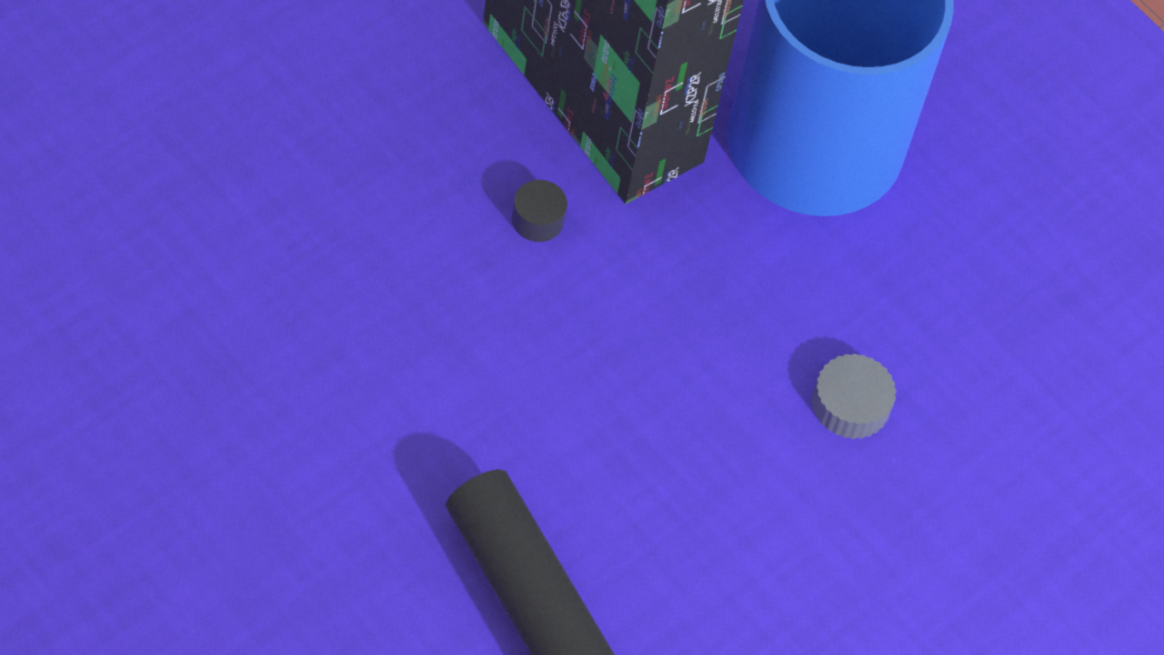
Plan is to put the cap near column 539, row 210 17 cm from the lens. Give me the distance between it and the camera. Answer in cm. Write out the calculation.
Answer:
Physical size ≈ 2.0 cm
Edge pixels: (513, 206), (565, 214)
Apparent size = √((565 − 513)² + (214 − 206)²) = 53 px
Focal length ≈ 3170 px
Distance = focal length × physical size ÷ apparent size = 3170 × 2.0 ÷ 53 = 119.6 cm
